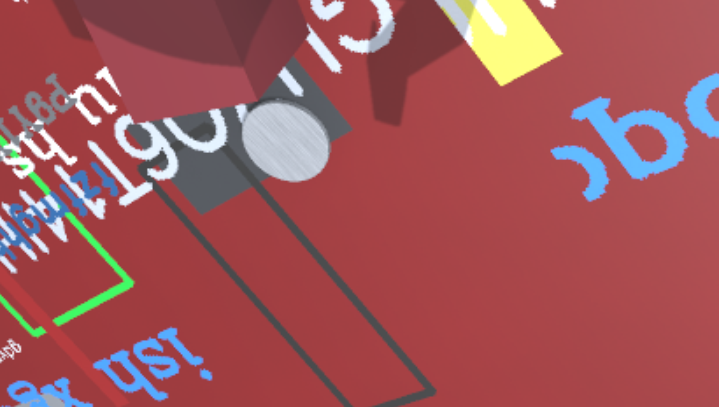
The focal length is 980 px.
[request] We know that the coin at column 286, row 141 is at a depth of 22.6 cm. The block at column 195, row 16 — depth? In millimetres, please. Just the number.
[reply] 179
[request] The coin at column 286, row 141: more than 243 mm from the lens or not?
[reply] nope
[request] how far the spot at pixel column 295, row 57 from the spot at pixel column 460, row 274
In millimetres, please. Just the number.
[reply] 65
